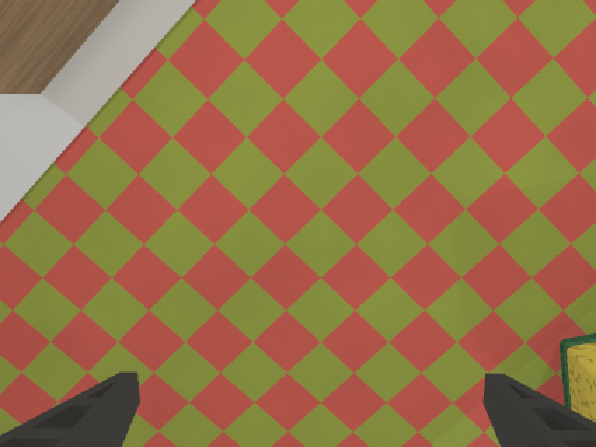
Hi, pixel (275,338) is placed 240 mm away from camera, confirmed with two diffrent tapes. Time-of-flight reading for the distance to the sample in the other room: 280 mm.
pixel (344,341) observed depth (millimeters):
239
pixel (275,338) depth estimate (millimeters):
240
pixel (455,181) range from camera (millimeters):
220
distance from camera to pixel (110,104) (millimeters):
216
